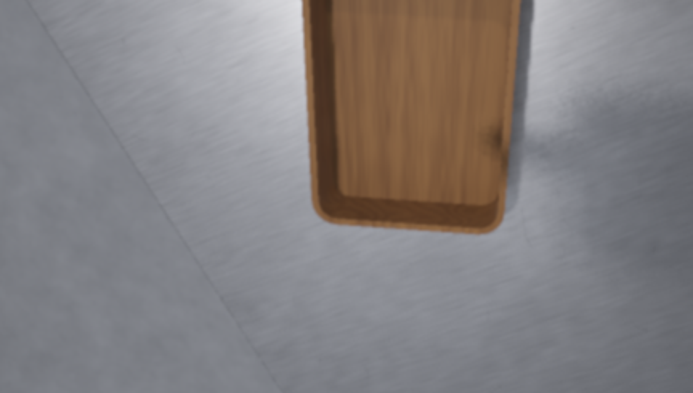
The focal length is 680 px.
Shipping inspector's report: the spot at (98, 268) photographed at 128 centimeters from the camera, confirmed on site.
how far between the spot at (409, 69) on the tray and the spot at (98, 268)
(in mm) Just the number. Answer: 1123
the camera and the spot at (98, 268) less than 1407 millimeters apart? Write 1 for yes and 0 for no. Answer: 1
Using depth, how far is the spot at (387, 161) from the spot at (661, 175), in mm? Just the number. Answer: 111
